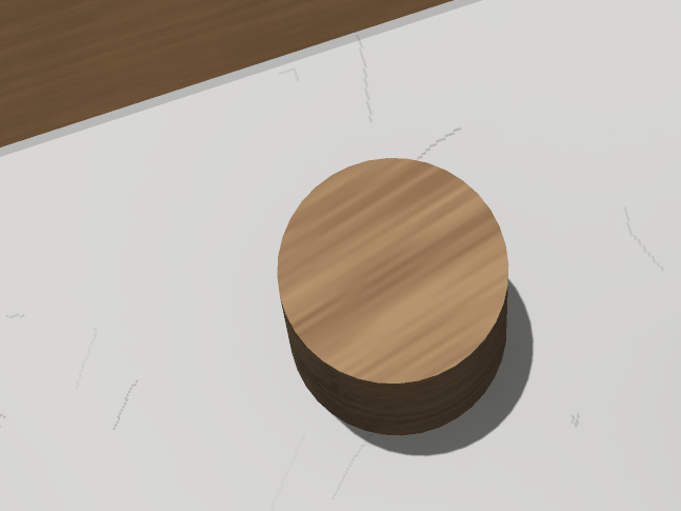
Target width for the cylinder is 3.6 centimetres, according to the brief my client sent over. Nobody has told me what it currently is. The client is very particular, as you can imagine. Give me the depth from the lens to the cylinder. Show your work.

Real size: about 3.2 cm
Opposite edges: (280, 296), (506, 296)
Apparent size = 506 - 280 = 226 px
Focal length: about 4140 px
Depth = focal length * real size / apparent size = 4140 * 3.2 / 226 = 58.6 cm
